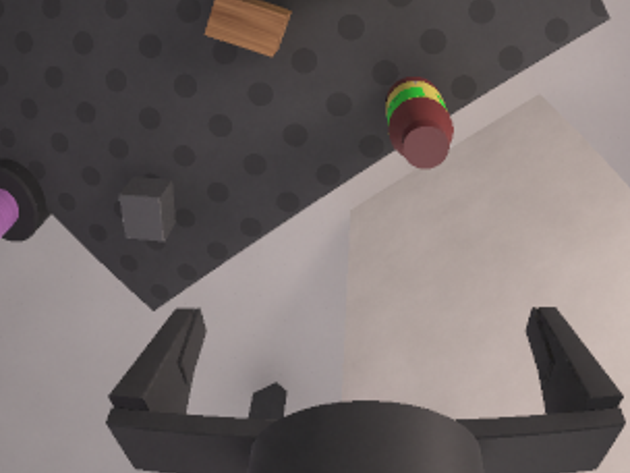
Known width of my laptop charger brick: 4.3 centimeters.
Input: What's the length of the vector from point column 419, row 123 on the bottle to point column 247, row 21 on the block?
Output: About 14.6 centimeters.
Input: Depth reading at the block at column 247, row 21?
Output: About 34.5 centimeters.
